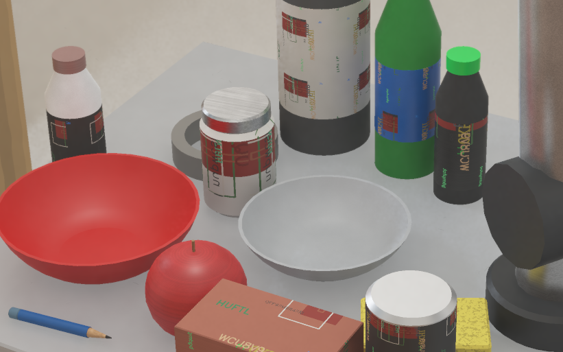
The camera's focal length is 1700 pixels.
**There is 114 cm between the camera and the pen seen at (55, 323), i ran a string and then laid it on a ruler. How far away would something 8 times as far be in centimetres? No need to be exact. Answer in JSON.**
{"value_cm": 912}

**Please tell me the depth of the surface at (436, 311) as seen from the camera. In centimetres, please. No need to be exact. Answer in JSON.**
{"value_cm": 98}

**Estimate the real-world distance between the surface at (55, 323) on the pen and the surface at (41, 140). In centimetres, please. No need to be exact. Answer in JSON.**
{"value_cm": 137}

